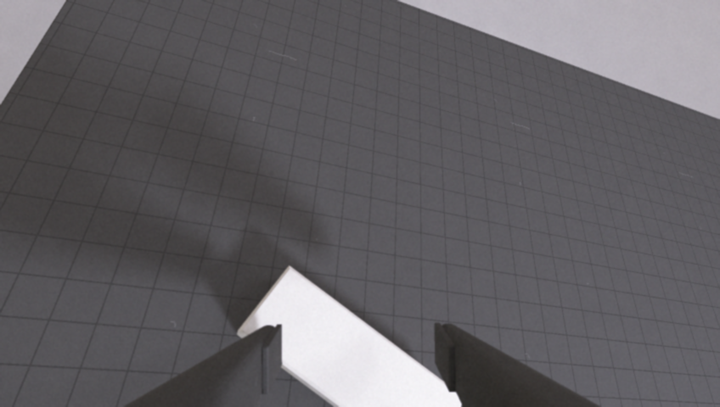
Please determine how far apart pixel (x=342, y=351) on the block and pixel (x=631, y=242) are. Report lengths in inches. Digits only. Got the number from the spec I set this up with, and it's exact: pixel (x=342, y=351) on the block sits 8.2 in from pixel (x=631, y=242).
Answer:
8.2
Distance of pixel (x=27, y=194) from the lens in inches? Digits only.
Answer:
5
